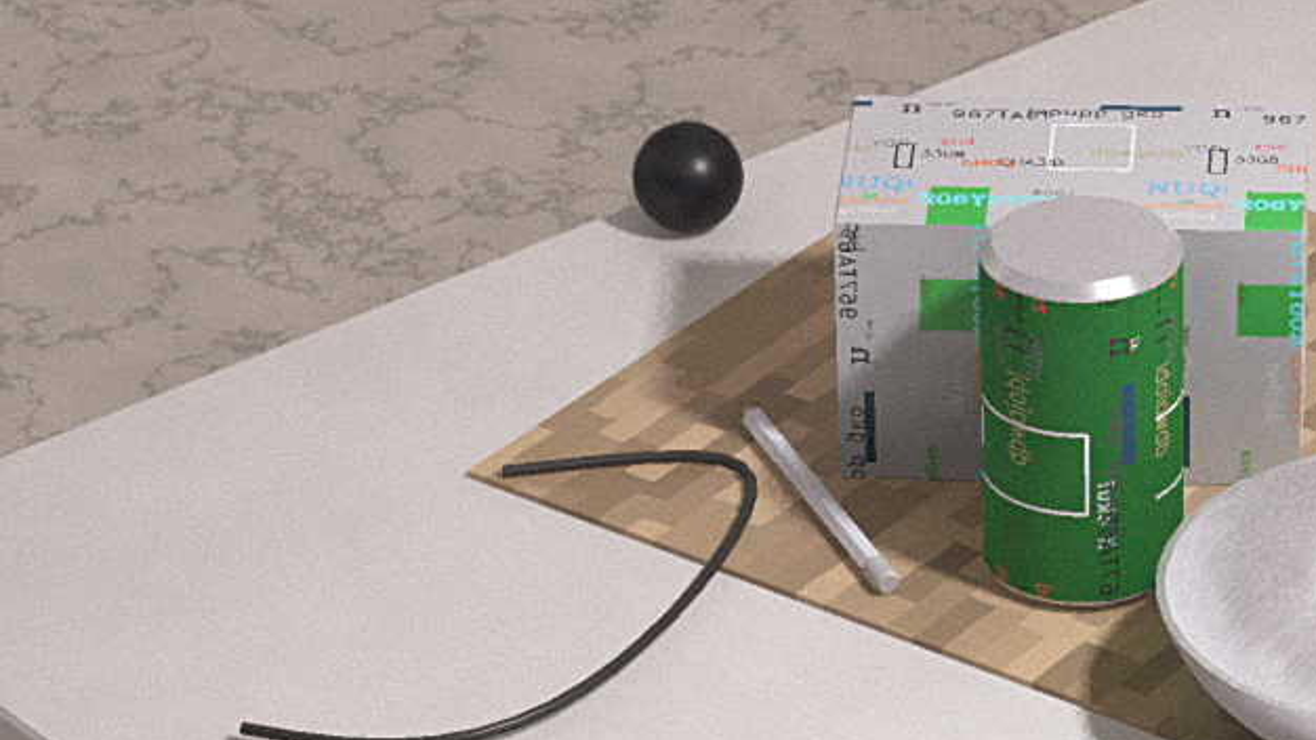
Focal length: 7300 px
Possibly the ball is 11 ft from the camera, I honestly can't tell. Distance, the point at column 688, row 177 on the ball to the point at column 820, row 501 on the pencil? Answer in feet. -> 0.7
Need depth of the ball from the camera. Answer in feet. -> 8.5
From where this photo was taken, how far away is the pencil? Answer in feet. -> 7.9
